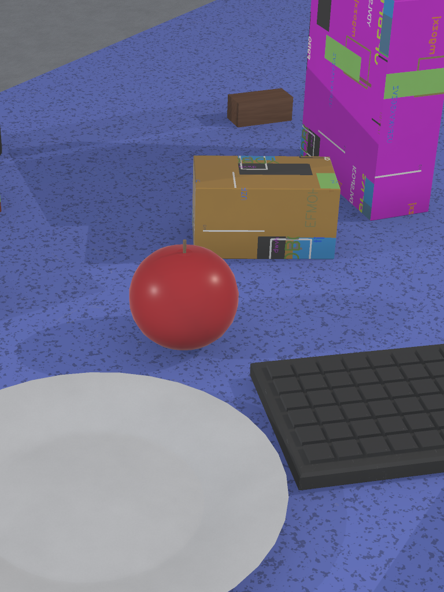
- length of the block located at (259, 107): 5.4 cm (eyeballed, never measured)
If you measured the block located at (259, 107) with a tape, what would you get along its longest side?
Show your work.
Distance ≈ 124.2 cm
Edges: (227, 111), (292, 103)
Apparent size = √((292 − 227)² + (111 − 103)²) = 65 px
Focal length ≈ 1110 px
Actual size = distance × apparent size / focal length = 124.2 × 65 / 1110 = 7.3 cm
